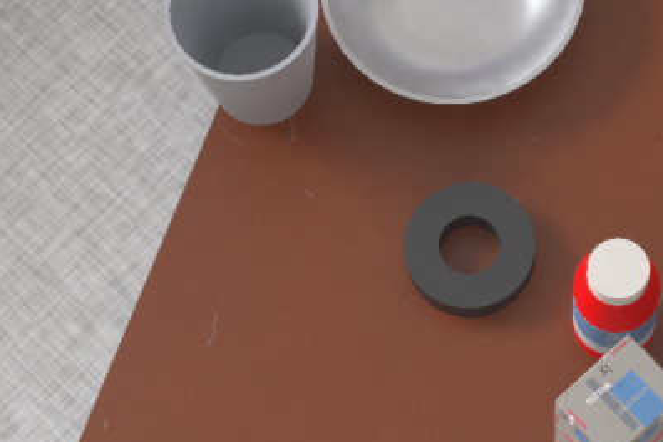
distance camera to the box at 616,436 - 1100 mm.
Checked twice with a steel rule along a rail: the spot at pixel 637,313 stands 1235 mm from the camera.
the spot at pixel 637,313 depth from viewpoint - 1235 mm.
